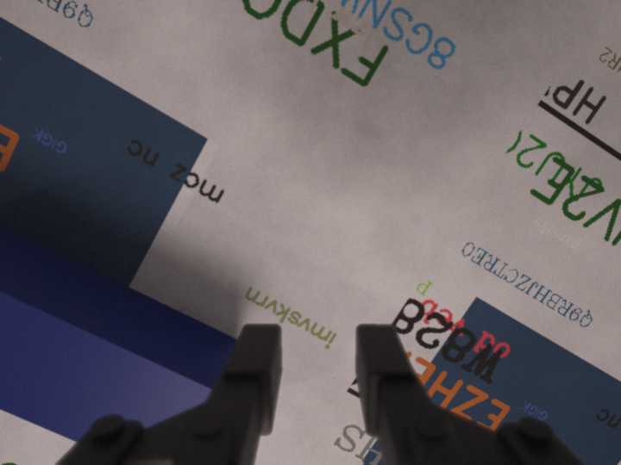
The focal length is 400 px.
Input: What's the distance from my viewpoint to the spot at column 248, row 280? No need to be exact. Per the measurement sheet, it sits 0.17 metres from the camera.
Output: 0.17 metres
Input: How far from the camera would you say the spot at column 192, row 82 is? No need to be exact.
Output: roughly 0.15 metres
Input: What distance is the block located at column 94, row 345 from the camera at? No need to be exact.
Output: roughly 0.13 metres
